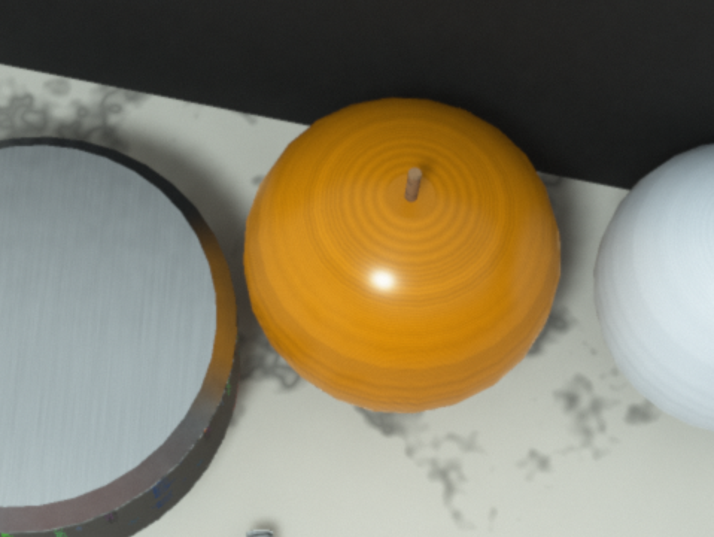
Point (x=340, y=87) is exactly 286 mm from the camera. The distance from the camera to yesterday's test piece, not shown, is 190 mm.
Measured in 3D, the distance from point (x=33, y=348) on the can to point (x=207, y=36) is 61 mm.
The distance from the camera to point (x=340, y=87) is 286 mm.
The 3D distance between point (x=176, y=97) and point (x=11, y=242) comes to 52 mm.
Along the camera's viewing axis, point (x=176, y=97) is 302 mm out.
